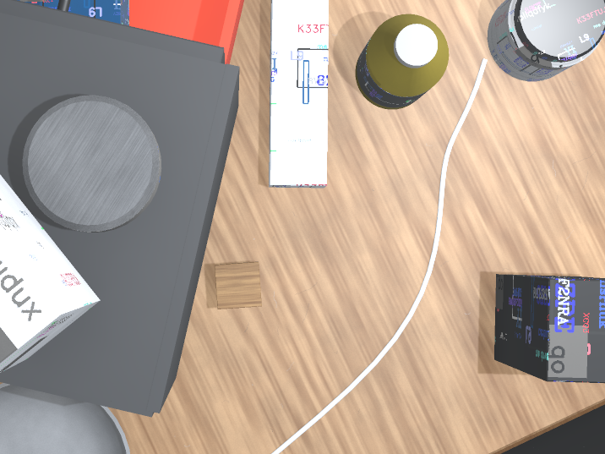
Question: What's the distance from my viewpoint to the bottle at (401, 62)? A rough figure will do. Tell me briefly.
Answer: The camera is 39 in from the bottle at (401, 62).

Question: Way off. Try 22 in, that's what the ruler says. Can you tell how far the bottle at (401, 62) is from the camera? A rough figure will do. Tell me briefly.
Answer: 22 in, as you mentioned.

